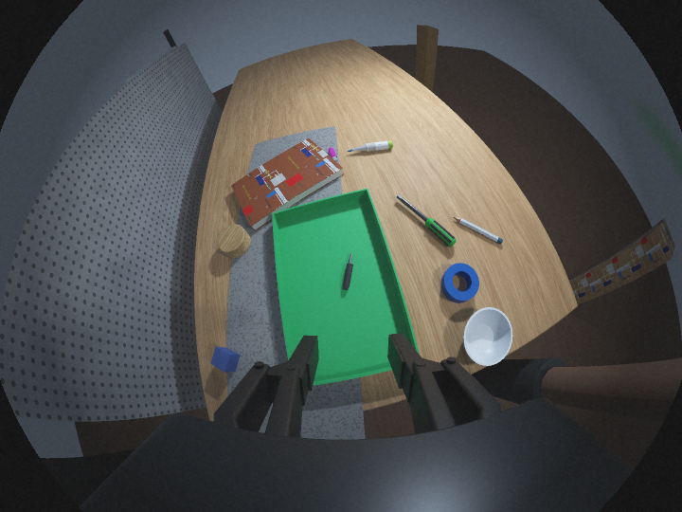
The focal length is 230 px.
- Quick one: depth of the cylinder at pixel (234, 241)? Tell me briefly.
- Roughly 37.2 centimetres.
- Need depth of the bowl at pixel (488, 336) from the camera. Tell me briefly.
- Its depth is about 27.5 centimetres.
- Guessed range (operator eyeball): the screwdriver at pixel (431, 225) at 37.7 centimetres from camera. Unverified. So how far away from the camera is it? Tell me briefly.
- 34.5 centimetres or so.
